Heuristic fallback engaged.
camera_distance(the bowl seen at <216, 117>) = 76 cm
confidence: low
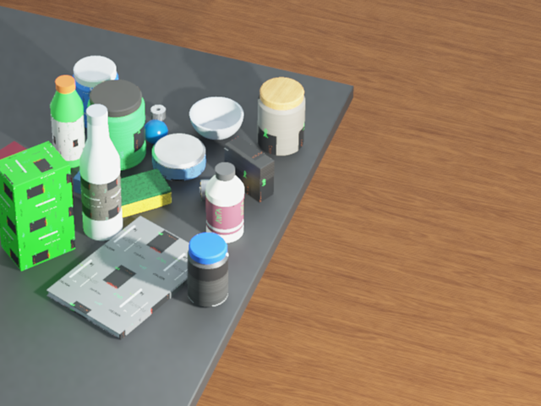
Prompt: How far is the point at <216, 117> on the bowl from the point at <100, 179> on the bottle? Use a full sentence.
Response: The 3D distance between the point at <216, 117> on the bowl and the point at <100, 179> on the bottle comes to 36 cm.

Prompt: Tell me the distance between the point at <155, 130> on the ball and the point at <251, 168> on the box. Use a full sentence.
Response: The direct distance between the point at <155, 130> on the ball and the point at <251, 168> on the box works out to 20 cm.

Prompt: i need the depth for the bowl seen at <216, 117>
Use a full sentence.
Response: Along the camera's viewing axis, the bowl seen at <216, 117> is 321 cm out.

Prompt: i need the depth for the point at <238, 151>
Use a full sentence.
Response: The point at <238, 151> has a depth from the camera of 305 cm.

